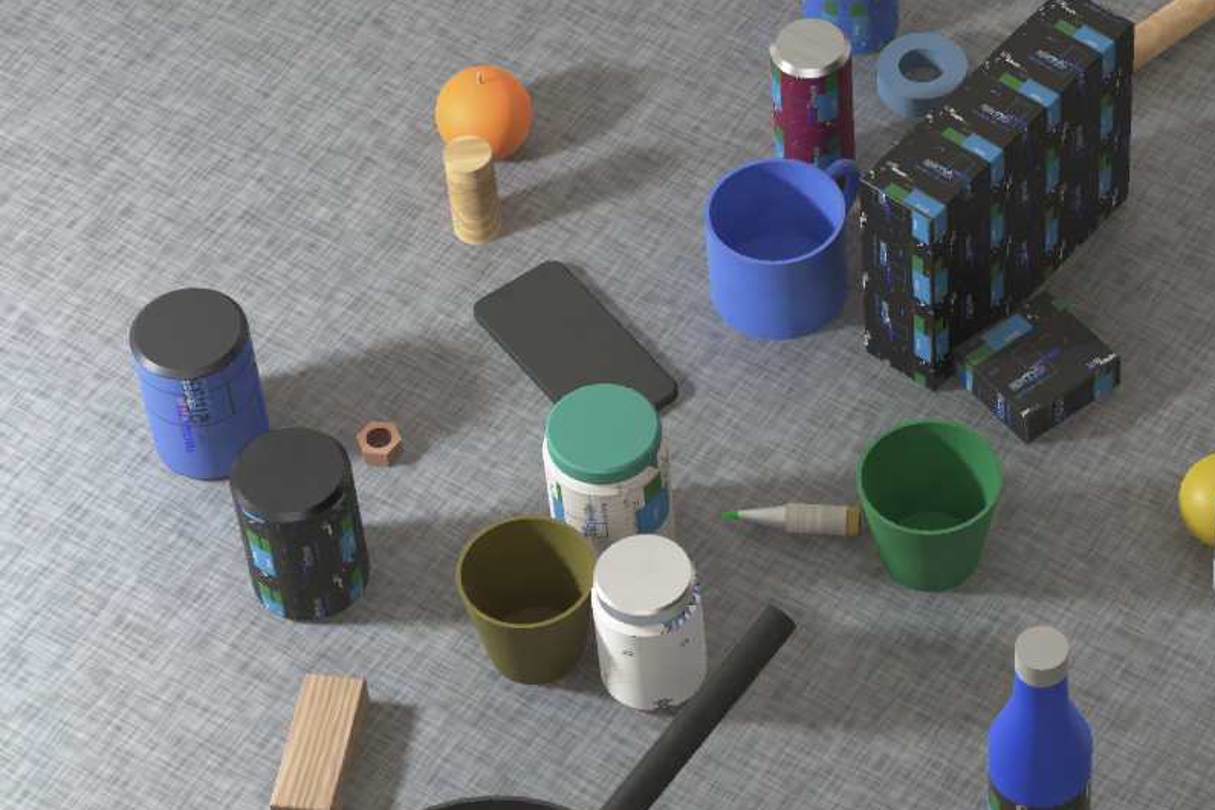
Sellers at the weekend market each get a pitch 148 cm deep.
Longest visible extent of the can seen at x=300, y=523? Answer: The true length of the can seen at x=300, y=523, not its pixel size, is 12 cm.
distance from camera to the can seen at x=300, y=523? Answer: The can seen at x=300, y=523 has a depth from the camera of 263 cm.
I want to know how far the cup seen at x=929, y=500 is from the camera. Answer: The distance between the lens and the cup seen at x=929, y=500 is 275 cm.
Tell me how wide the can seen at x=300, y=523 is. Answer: The can seen at x=300, y=523 measures 7 cm across.
